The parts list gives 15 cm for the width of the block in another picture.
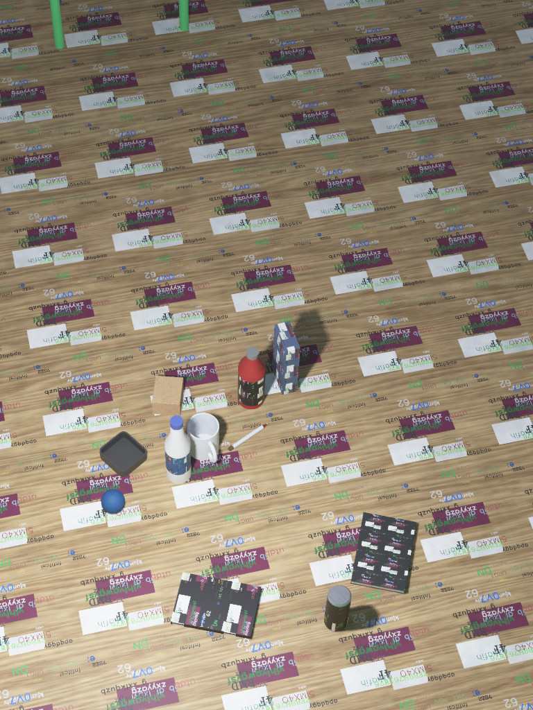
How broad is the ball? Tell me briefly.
For the ball, the width is 5 cm.
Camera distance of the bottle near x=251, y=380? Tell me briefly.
The camera depth at the bottle near x=251, y=380 is 349 cm.
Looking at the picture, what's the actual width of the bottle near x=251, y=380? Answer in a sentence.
The physical width of the bottle near x=251, y=380 comes out to 6 cm.
